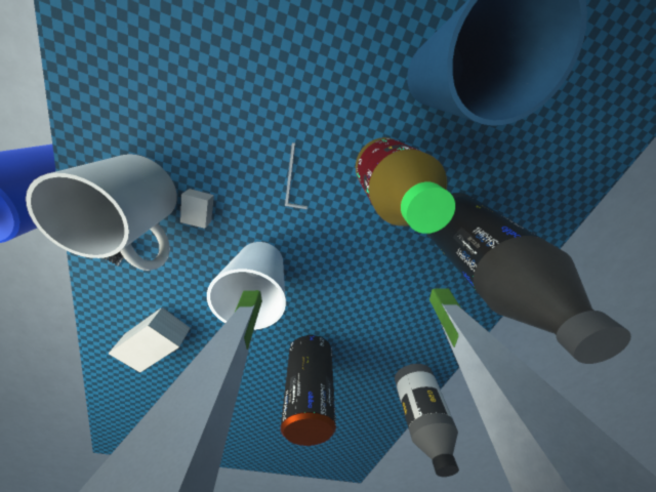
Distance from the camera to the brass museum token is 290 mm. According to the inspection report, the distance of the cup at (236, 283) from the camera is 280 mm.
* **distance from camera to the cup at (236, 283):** 280 mm
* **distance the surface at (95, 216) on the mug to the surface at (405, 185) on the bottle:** 265 mm
